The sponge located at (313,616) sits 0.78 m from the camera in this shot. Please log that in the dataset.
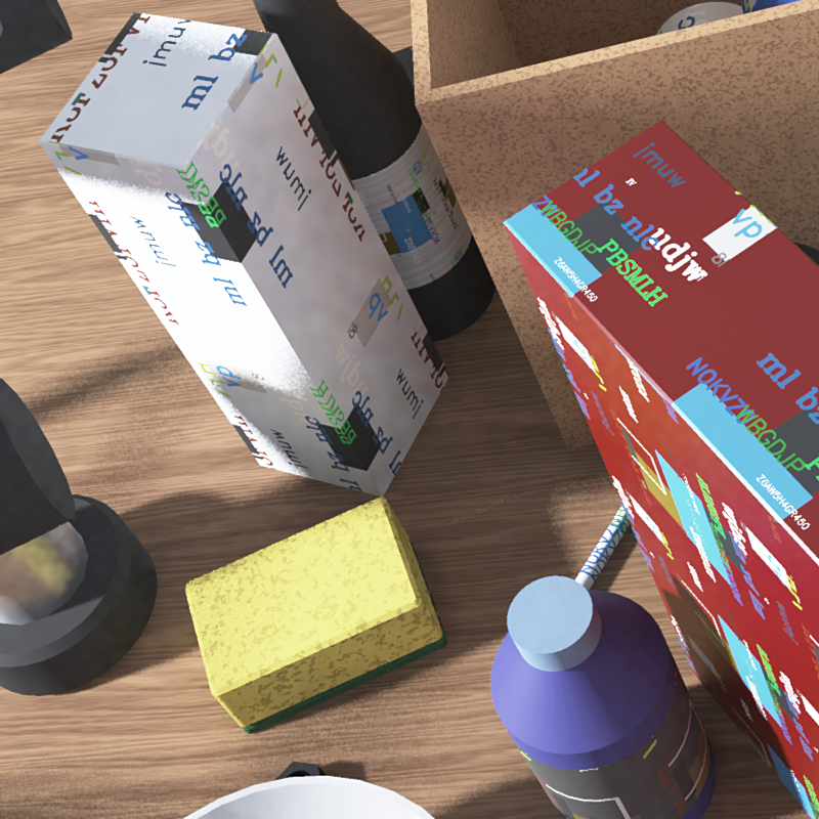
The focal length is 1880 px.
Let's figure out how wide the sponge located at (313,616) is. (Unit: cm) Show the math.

Depth ~ 78.0 cm (given)
Edges: (205, 664), (421, 568)
Apparent size = sqrt((421 - 205)**2 + (664 - 568)**2) = 236 px
Physical size = depth * apparent size / focal length = 78.0 * 236 / 1880 = 9.8 cm
